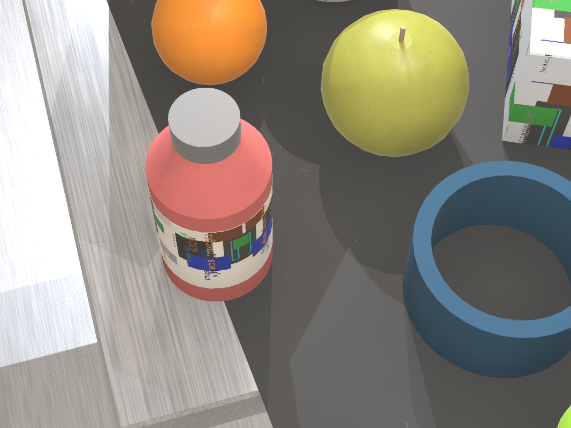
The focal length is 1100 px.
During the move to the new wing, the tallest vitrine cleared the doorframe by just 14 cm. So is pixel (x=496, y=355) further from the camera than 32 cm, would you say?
Yes
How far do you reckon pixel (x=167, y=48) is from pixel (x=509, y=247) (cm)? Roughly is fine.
21 cm
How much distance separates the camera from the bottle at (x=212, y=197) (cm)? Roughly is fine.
47 cm
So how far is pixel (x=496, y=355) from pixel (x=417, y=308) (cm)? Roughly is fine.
4 cm
